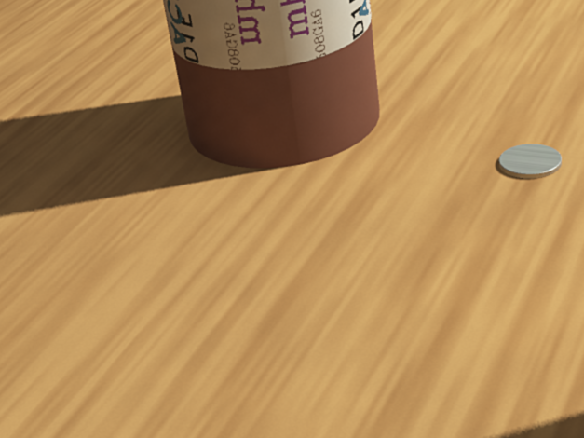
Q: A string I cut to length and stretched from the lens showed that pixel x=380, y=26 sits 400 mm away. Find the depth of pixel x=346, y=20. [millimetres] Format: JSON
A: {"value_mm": 313}
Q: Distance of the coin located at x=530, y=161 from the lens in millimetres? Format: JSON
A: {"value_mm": 308}
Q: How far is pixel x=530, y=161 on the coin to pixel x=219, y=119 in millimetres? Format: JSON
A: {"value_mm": 84}
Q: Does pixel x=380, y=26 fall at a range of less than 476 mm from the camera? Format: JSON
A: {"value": true}
